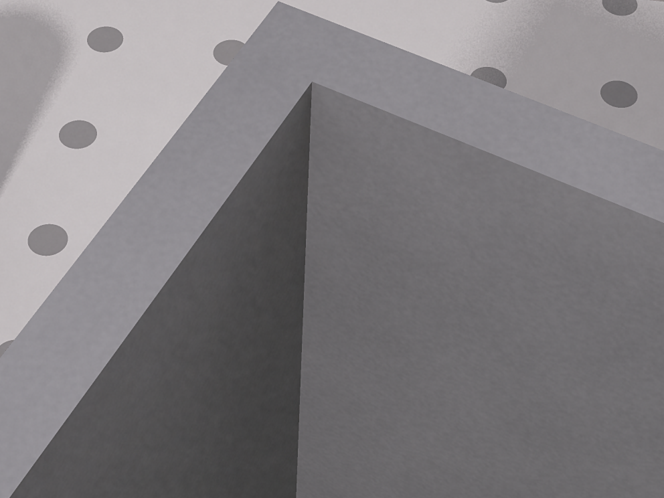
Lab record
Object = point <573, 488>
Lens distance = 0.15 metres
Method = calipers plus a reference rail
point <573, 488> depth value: 0.15 metres
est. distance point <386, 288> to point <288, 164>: 0.02 metres
